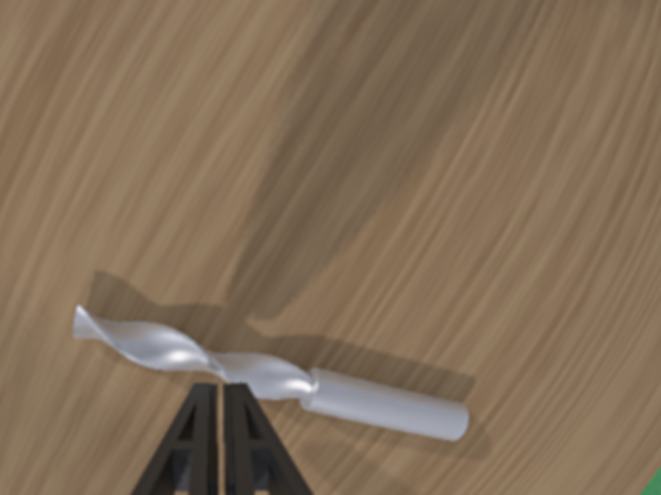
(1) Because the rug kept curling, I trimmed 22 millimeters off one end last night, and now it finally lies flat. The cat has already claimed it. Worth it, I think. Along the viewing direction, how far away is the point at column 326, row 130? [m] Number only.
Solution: 0.116
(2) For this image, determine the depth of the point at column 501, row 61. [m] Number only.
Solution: 0.122
